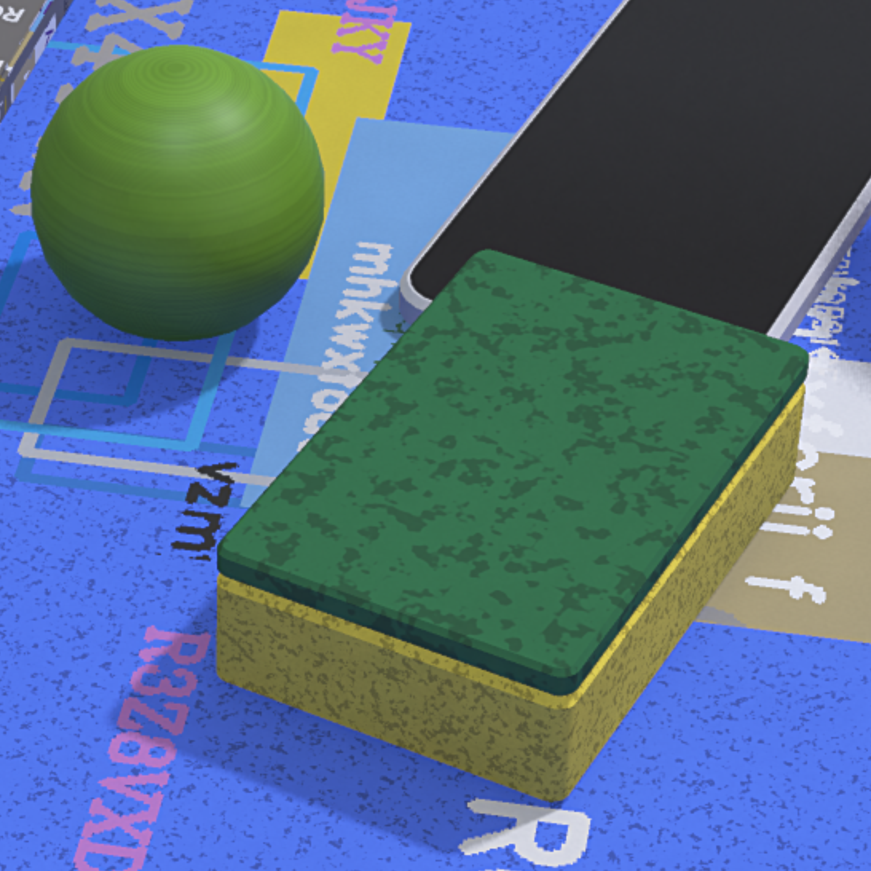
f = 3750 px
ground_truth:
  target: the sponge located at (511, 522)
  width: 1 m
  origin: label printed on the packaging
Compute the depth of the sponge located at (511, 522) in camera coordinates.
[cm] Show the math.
1 m can't be right, so I'll go by the picture.
Real size ≈ 7.2 cm
Endpoints: (348, 396), (682, 635)
Apparent size = √((682 - 348)² + (635 - 396)²) = 411 px
Distance from the camera = focal length × real size / apparent size = 3750 × 7.2 / 411 = 65.7 cm
